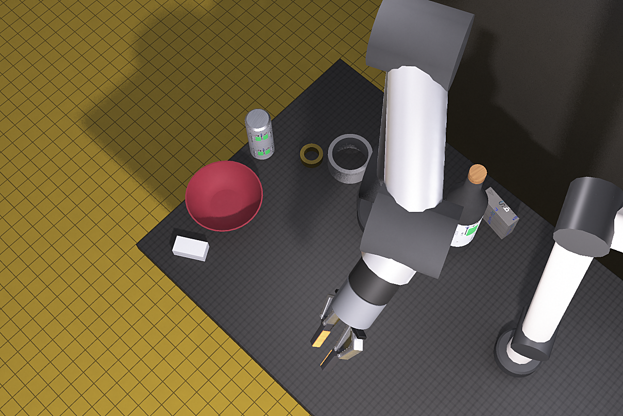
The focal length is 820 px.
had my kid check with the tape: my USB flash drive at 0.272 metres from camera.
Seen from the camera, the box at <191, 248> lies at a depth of 1.664 metres.
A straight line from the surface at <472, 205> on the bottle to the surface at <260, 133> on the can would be 0.455 metres long.
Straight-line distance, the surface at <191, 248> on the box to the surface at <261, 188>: 0.188 metres.
